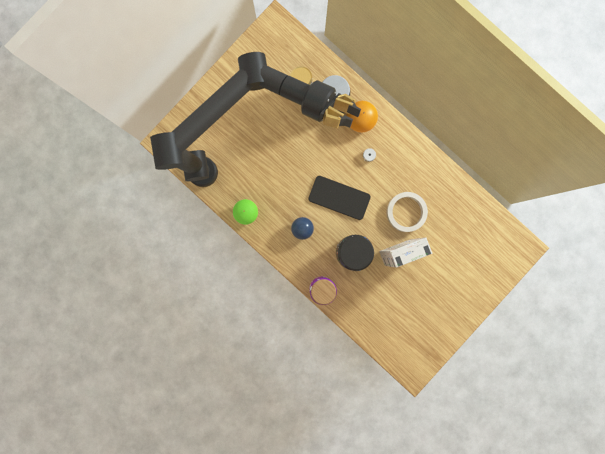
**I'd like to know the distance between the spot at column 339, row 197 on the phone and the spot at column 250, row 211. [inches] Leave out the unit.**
9

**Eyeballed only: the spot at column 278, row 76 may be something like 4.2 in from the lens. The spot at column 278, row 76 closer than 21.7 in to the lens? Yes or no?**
no

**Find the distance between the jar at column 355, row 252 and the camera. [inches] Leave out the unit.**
54.5

